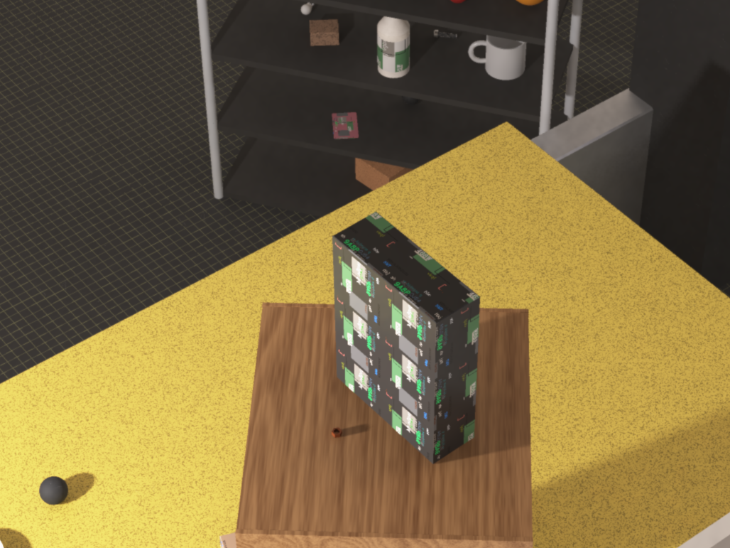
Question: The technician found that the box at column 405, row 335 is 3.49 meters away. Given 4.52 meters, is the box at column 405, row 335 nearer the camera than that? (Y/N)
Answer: Y

